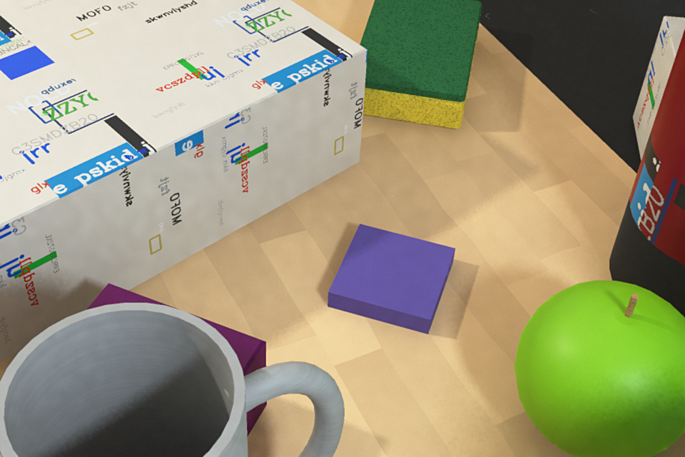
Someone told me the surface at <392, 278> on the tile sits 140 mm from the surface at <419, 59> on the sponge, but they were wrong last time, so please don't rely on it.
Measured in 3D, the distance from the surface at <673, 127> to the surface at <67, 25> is 279 mm.
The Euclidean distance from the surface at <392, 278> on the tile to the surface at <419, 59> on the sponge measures 153 mm.
